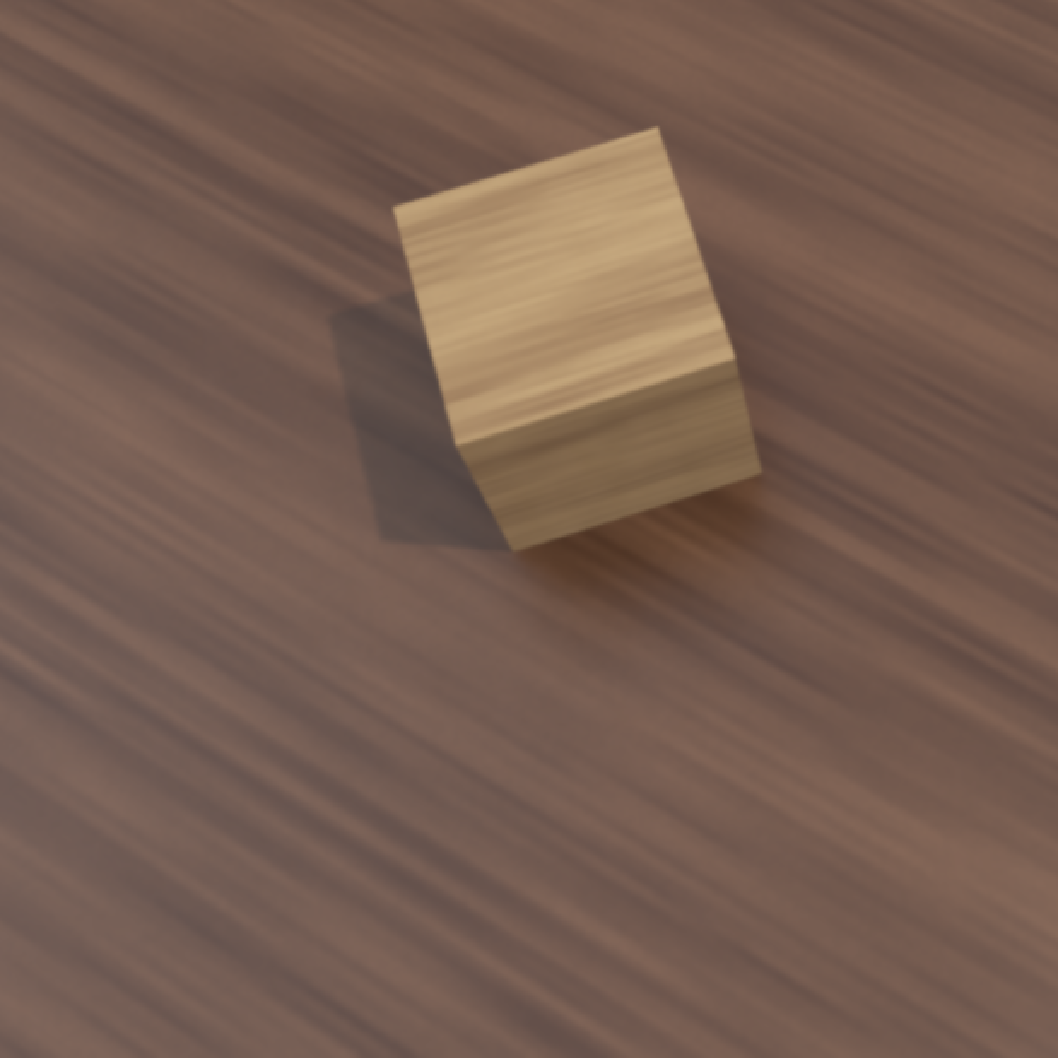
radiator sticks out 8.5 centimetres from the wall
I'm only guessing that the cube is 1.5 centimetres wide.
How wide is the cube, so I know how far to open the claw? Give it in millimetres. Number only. 25
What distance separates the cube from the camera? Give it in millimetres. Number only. 192
